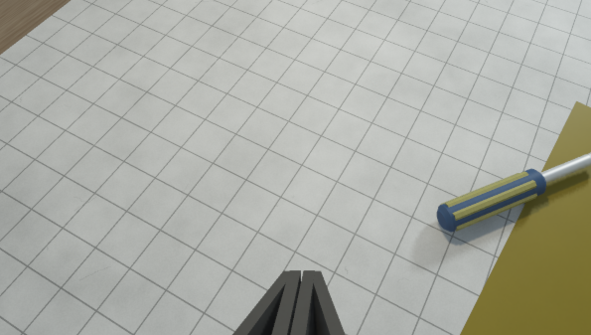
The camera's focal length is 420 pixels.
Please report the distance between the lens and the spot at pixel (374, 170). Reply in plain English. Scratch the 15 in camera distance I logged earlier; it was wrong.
Estimated at 11.2 in.

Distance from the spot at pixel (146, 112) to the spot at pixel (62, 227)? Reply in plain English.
Somewhere around 3.7 in.

